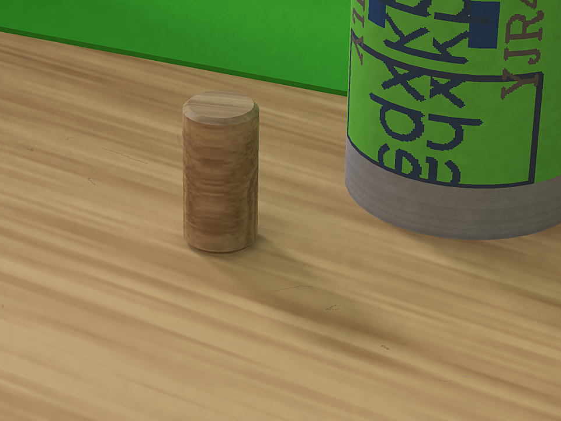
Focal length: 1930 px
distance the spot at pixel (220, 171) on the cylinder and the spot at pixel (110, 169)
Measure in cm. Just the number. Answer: 6.2
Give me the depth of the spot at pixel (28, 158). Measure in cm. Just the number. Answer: 53.4
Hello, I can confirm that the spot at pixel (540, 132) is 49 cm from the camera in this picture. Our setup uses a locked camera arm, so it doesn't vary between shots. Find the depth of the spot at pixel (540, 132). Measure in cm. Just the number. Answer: 49
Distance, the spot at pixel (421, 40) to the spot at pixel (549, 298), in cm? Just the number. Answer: 7.1
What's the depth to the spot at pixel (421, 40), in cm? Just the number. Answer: 47.9
